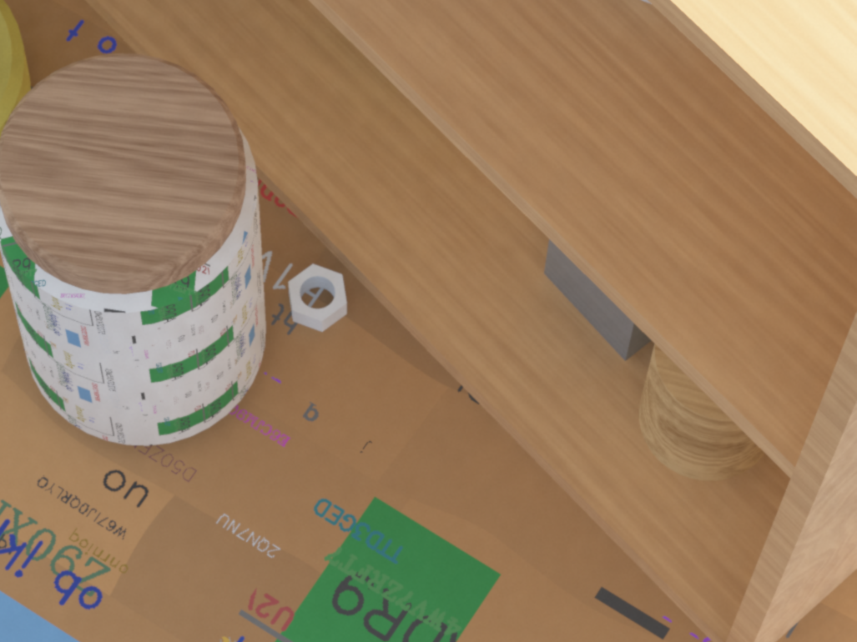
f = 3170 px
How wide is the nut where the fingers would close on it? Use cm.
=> 1.9 cm
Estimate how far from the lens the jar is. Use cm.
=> 97.5 cm
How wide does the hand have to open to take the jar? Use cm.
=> 8.4 cm
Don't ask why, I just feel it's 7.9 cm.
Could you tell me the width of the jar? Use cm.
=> 8.4 cm
